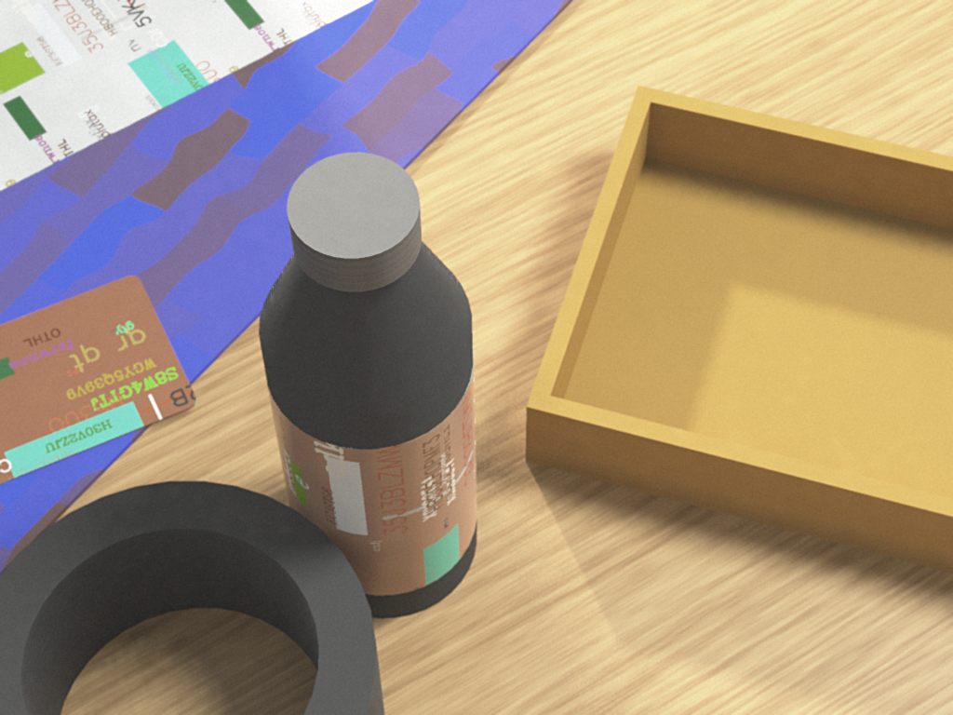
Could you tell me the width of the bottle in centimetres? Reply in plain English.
The bottle: about 5.1 centimetres.
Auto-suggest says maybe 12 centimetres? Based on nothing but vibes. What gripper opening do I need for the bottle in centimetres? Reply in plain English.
5.1 centimetres, roughly.
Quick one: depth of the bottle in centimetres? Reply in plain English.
The camera is 47.9 centimetres from the bottle.
